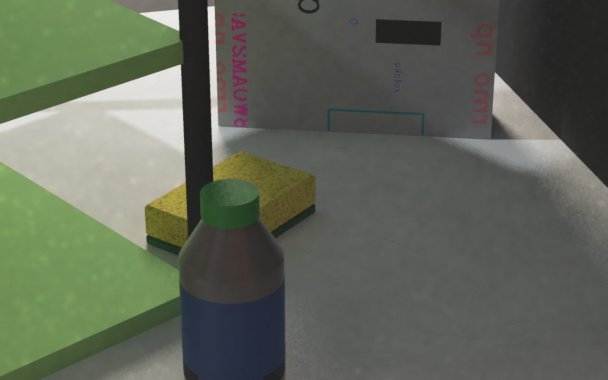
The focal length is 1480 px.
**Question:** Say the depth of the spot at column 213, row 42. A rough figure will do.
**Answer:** 1.26 m.

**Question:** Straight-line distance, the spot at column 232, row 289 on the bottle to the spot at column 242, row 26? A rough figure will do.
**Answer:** 0.36 m.

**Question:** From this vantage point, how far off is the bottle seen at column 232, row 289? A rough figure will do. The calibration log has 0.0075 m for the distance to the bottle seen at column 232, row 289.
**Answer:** 0.0075 m can't be right. It looks like about 0.75 m.

